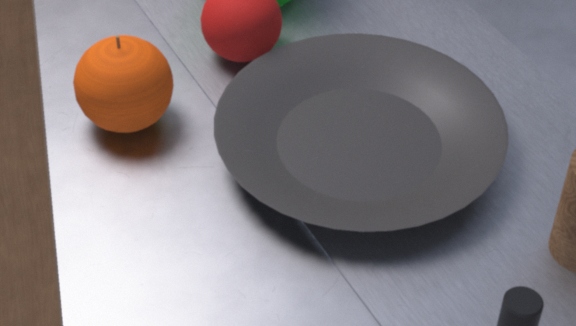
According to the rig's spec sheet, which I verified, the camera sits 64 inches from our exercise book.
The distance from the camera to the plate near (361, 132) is 31 inches.
